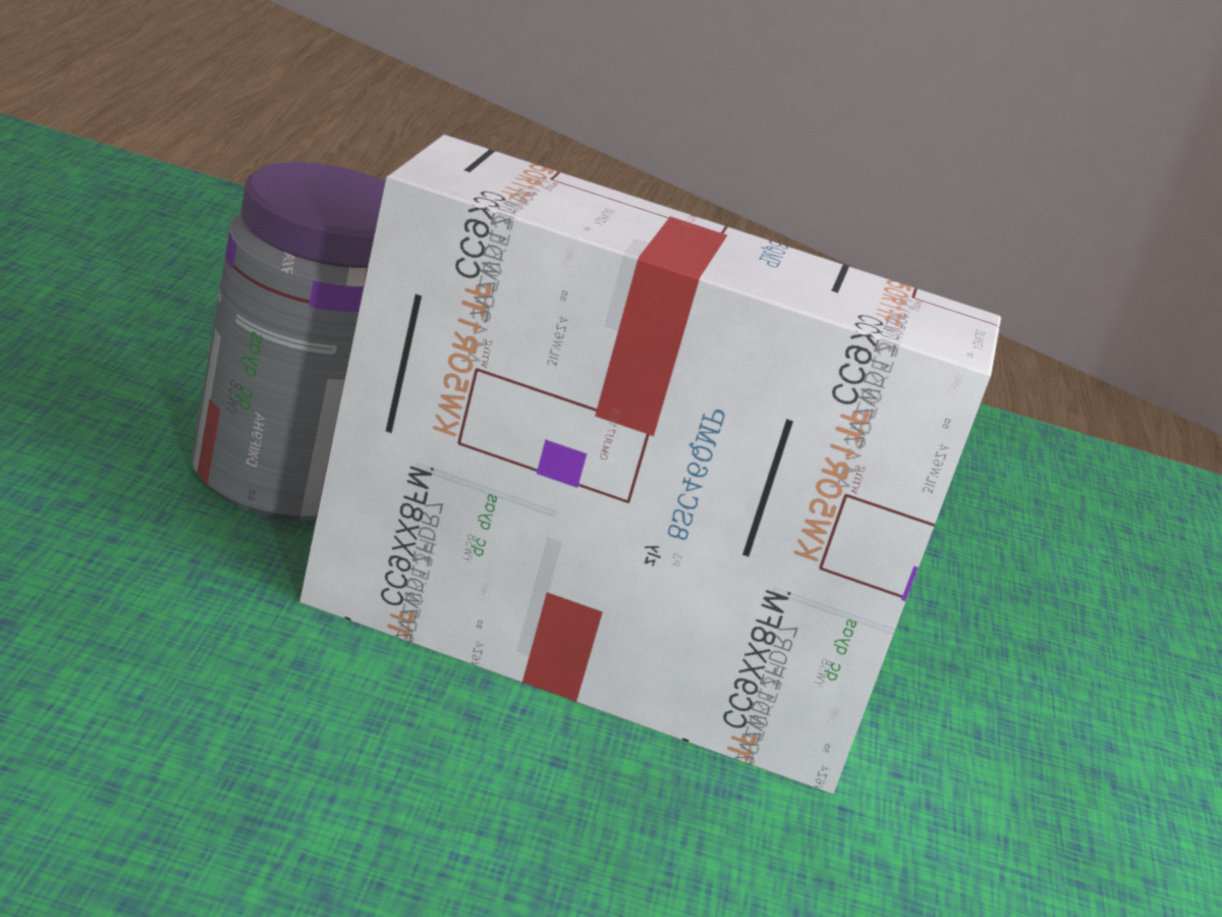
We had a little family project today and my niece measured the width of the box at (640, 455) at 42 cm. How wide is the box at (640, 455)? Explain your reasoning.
Physical size = 42.0 cm (as stated)
There's nothing to calculate: the width is 42.0 cm.
